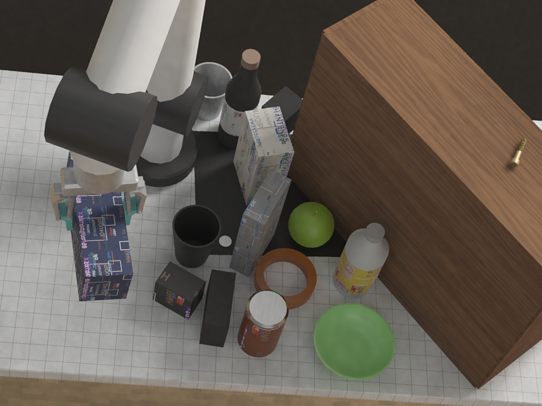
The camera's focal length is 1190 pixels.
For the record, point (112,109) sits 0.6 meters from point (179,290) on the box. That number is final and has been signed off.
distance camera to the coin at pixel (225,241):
2.5 meters
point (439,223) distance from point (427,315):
0.3 meters
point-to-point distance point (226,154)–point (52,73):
0.8 meters
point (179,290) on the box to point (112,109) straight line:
0.6 meters
